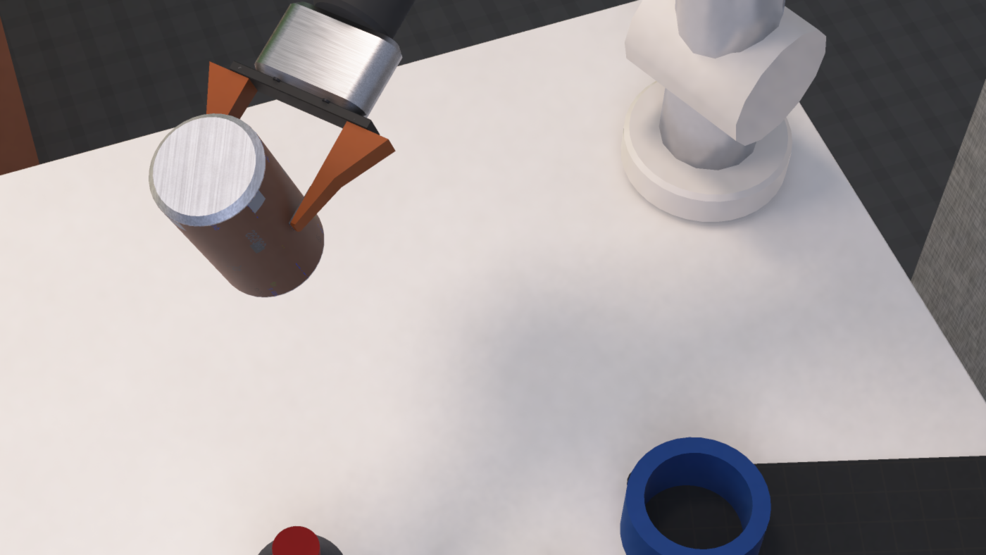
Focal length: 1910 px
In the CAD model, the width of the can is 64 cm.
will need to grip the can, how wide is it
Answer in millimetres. About 64 mm, going by the photo. Is 64 cm a typo?
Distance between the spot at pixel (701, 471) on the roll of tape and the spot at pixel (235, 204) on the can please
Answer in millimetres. Approximately 494 mm.
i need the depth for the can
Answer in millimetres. Maybe 1013 mm.
